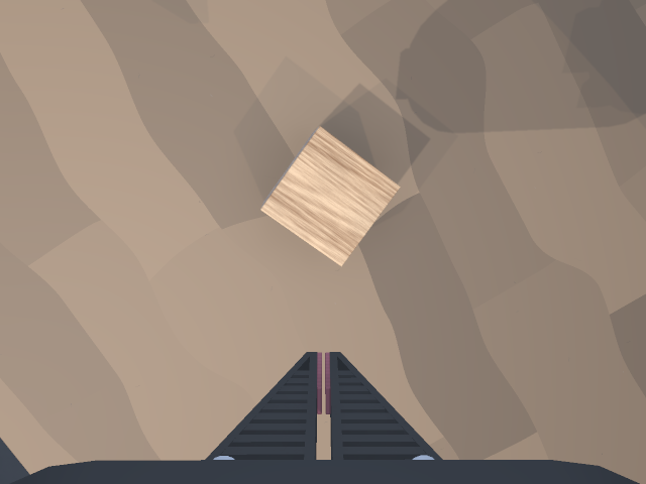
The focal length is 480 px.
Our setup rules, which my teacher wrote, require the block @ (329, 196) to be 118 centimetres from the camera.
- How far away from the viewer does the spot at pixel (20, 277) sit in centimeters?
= 30
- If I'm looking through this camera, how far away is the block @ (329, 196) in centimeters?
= 25.4
